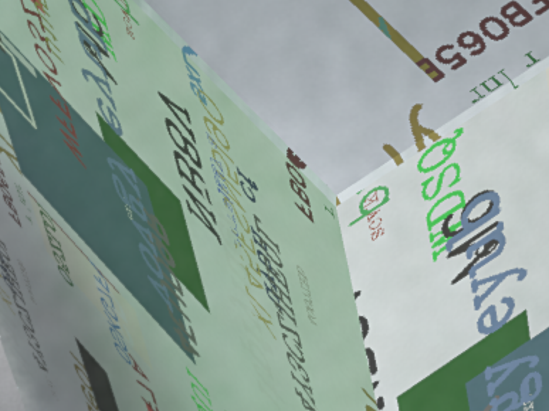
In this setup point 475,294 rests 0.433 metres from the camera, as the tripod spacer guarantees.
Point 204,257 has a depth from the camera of 0.468 metres.
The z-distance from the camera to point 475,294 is 0.433 metres.
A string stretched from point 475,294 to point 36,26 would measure 0.082 metres.
